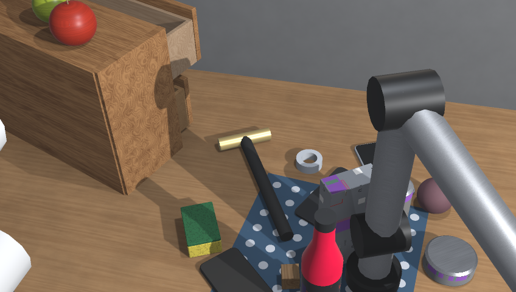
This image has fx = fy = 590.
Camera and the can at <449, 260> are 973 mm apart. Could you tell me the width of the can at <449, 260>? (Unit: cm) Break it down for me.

Distance = 97.3 cm, as given
Edge pixels: (424, 252), (475, 269)
Size in pixels = √((475 − 424)² + (269 − 252)²) = 54 px
Physical size = distance × size in pixels / focal length = 97.3 × 54 / 590 = 8.9 cm
